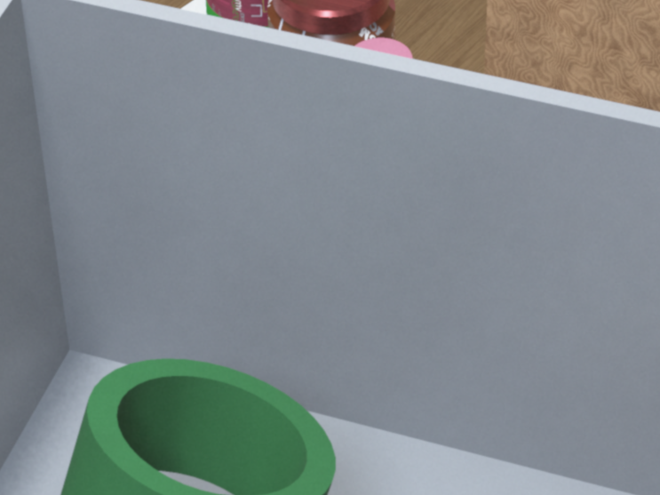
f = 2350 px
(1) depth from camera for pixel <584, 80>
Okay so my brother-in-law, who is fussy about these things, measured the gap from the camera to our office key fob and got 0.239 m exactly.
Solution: 1.54 m.
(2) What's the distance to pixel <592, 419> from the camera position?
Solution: 1.015 m.
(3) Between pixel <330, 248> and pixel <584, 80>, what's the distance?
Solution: 0.578 m.
